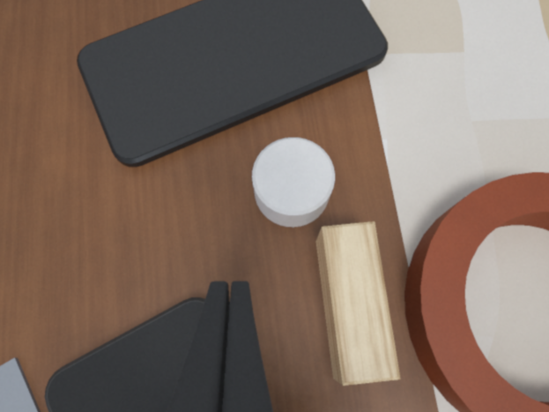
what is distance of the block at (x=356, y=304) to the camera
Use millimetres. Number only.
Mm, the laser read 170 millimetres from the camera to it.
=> 170
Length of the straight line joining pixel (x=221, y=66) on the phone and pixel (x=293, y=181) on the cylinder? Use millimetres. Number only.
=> 75
